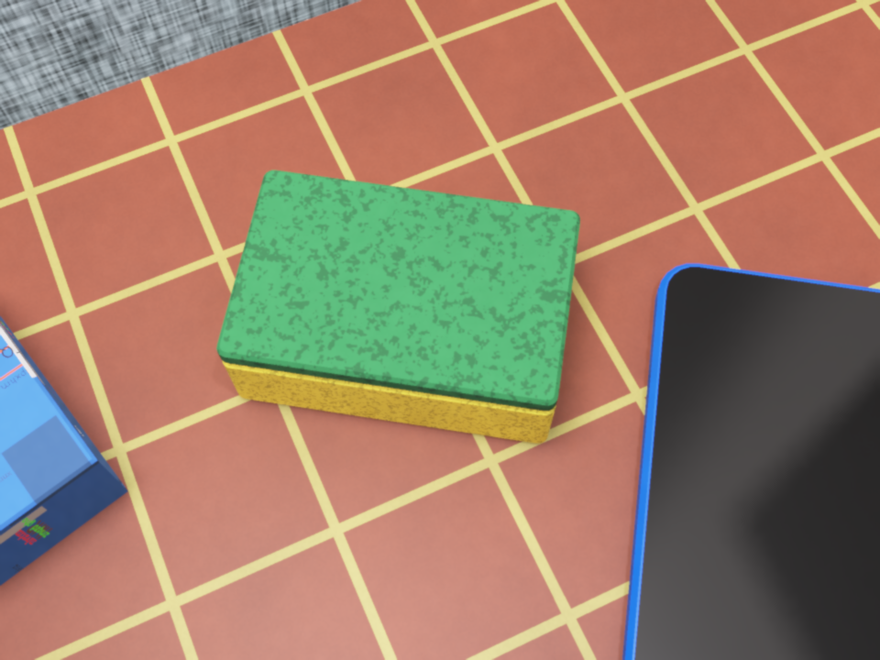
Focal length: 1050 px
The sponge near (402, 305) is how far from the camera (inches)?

10.5 inches

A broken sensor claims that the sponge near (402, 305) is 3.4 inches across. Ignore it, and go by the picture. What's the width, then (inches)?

3.3 inches

